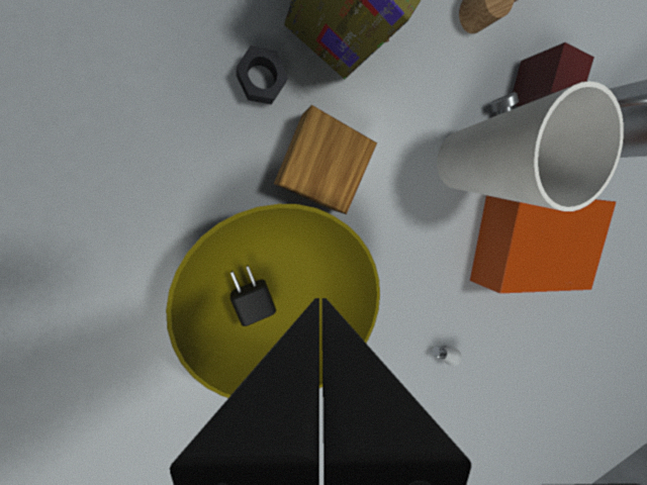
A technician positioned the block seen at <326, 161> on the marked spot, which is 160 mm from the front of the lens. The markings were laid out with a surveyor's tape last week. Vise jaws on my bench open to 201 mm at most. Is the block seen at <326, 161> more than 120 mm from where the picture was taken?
yes
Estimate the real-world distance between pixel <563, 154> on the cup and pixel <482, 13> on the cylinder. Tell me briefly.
Straight line: 102 mm.
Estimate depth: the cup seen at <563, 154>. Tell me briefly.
171 mm from the camera.
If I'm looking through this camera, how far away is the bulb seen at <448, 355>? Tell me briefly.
238 mm.
